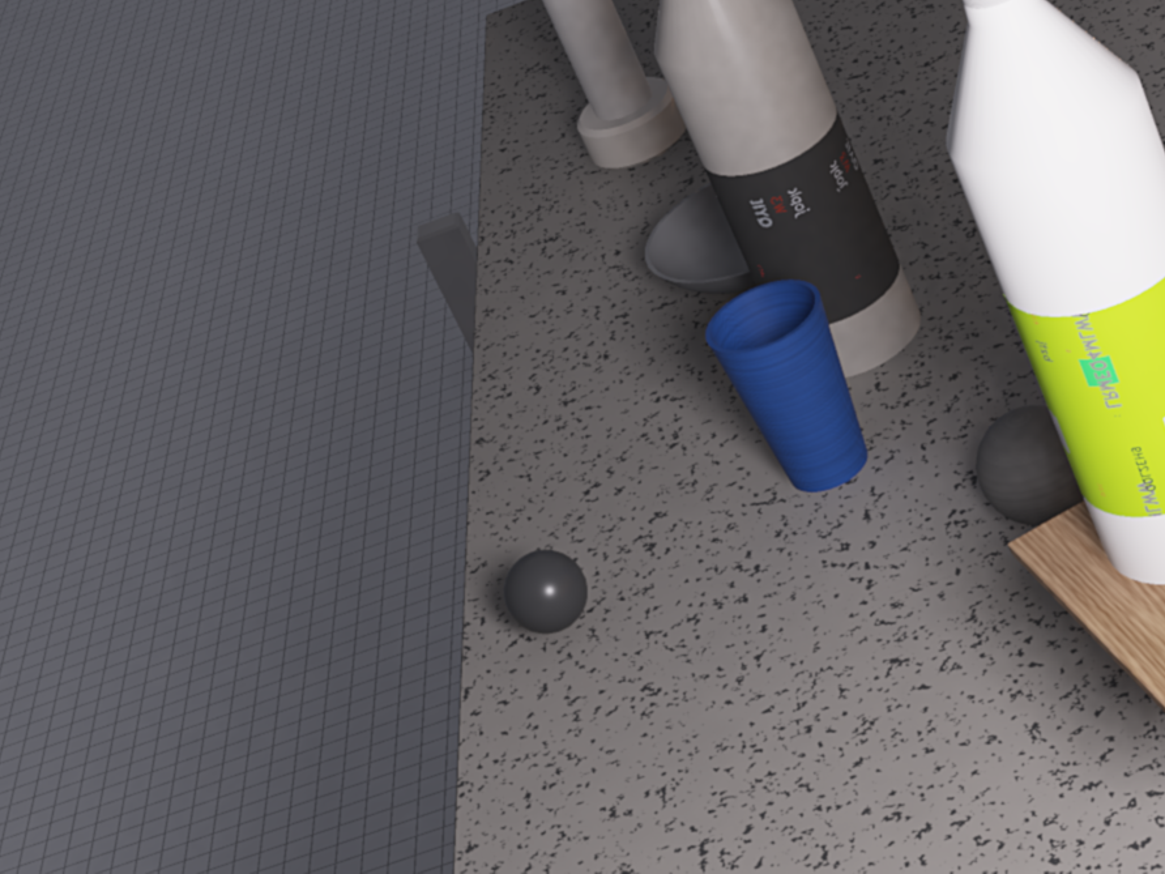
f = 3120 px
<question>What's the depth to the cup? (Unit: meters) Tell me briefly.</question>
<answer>Roughly 1.8 m.</answer>
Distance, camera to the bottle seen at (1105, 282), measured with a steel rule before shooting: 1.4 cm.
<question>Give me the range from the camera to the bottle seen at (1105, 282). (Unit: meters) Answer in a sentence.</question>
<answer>It looks closer to 1.35 m, so I'd double-check that 1.4 cm.</answer>
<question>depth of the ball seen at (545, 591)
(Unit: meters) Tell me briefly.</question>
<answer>About 1.8 m.</answer>
